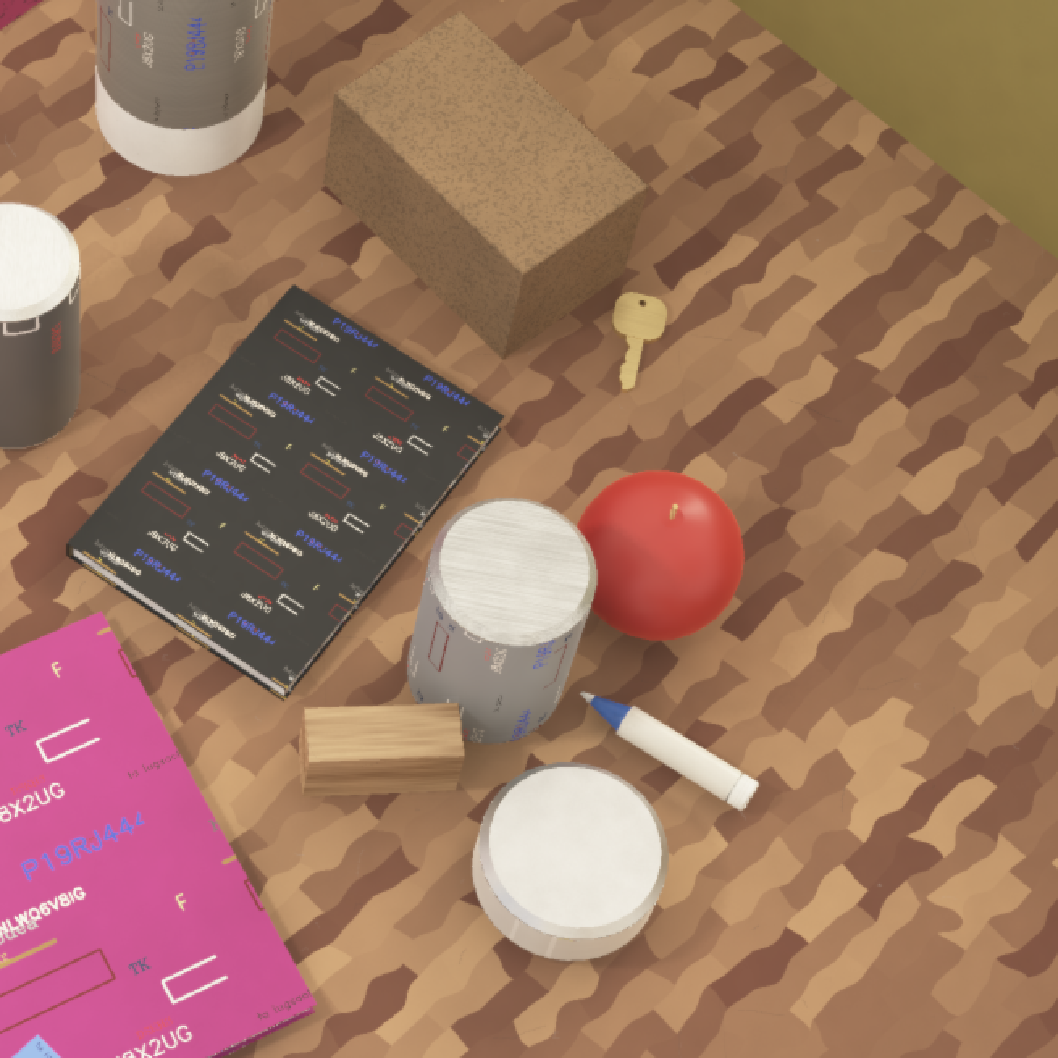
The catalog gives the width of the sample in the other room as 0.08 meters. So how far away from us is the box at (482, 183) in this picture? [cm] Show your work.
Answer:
Real size ≈ 11.2 cm
Opposite edges: (402, 261), (558, 102)
Size in the image = √((558 - 402)² + (261 - 102)²) = 223 px
Focal length ≈ 2900 px
Distance = focal length · real size / size in the image = 2900 · 11.2 / 223 = 145.7 cm
